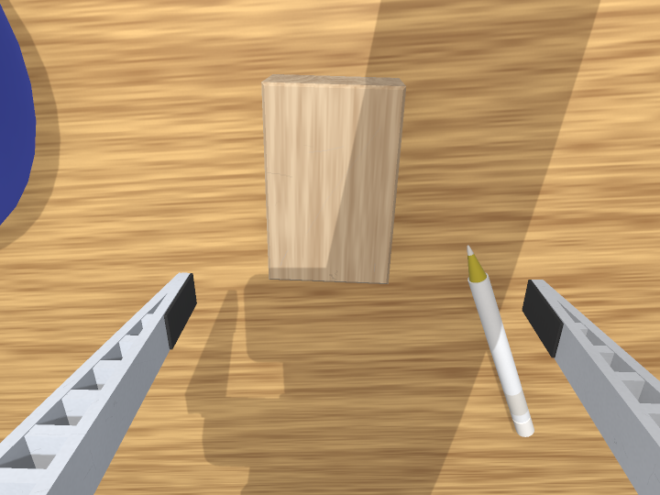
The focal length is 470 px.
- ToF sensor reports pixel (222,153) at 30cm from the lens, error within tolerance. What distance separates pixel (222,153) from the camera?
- 30cm
